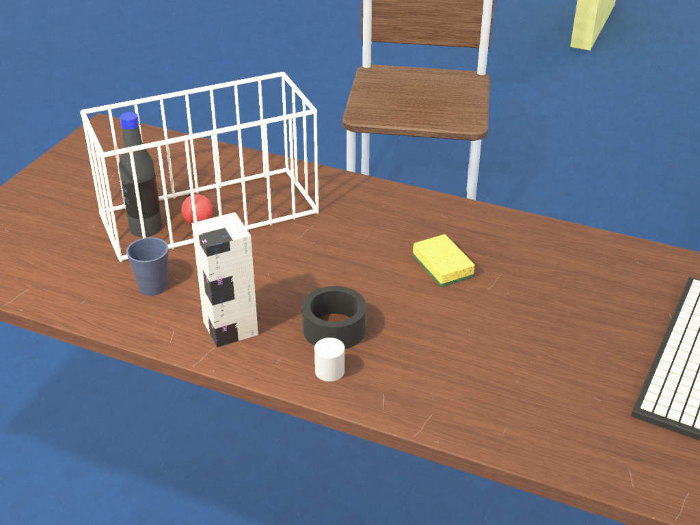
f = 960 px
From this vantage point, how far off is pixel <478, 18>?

Roughly 3.03 meters.

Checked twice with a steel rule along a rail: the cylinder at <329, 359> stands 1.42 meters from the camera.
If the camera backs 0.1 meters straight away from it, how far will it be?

1.52 meters.

